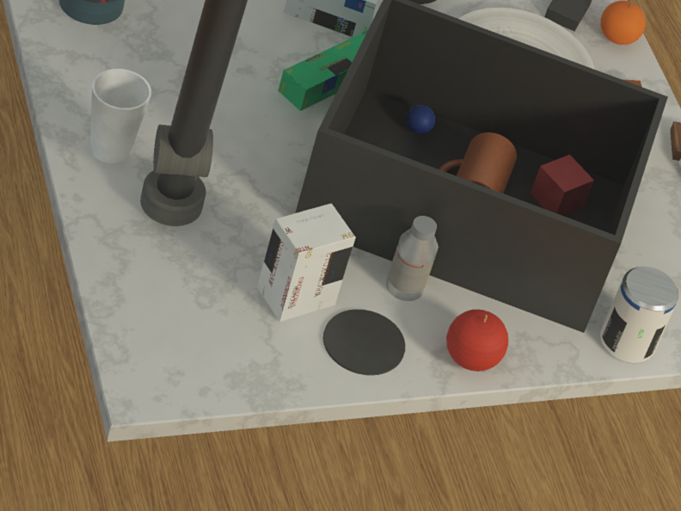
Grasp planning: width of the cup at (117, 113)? 0.2 ft
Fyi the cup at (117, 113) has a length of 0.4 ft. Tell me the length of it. 0.4 ft
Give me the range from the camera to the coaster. 9.4 ft
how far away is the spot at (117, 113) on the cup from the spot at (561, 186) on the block 2 ft
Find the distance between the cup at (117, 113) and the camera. 9.5 ft
